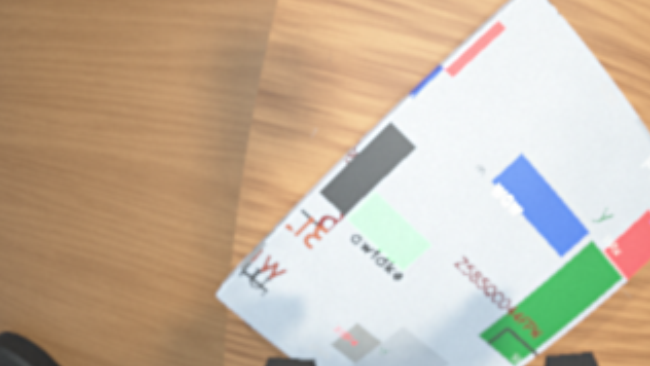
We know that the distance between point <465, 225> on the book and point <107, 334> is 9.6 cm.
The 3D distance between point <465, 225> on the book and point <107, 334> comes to 9.6 cm.
